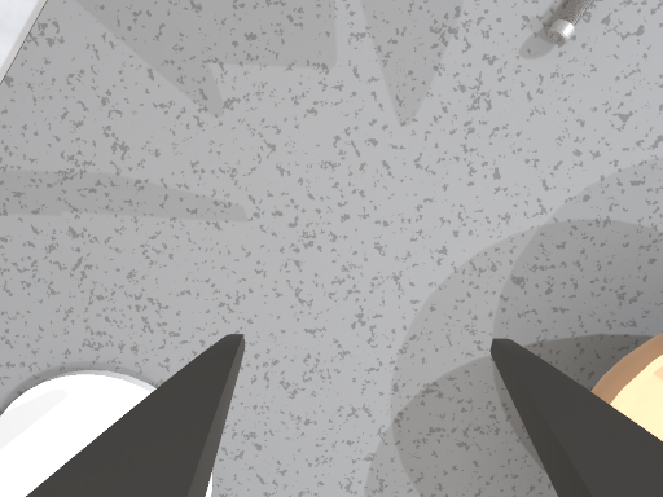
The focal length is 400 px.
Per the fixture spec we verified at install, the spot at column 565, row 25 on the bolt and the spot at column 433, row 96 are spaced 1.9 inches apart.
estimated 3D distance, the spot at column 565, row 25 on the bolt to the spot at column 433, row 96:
1.9 inches
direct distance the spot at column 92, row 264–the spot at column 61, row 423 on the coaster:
2.7 inches
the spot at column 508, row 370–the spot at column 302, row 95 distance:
4.6 inches
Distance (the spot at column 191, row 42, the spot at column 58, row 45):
2 inches
